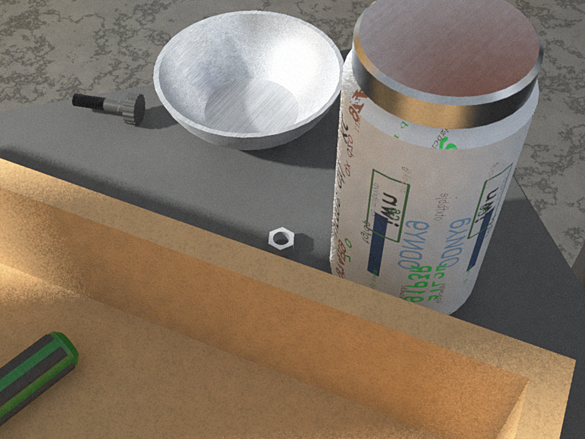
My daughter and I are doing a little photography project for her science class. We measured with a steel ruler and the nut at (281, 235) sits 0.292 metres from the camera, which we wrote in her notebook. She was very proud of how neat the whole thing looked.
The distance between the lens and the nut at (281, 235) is 0.292 metres.
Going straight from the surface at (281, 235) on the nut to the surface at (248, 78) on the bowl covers 0.093 metres.
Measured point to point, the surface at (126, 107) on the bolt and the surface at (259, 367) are 0.135 metres apart.
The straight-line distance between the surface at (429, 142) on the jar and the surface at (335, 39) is 1.083 metres.
